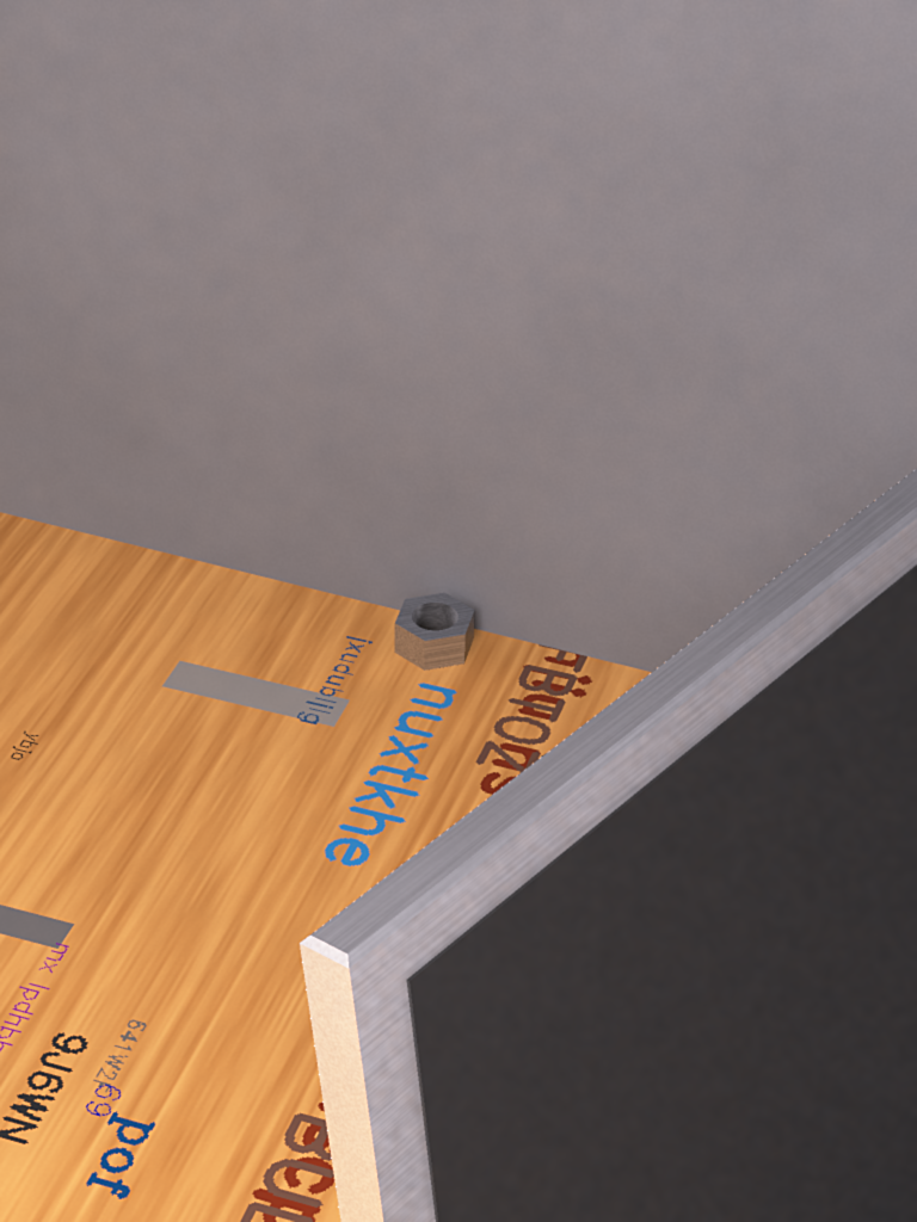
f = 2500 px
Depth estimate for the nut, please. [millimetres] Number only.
662

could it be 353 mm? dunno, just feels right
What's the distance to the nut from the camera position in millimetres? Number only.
662

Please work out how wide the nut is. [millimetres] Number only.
21

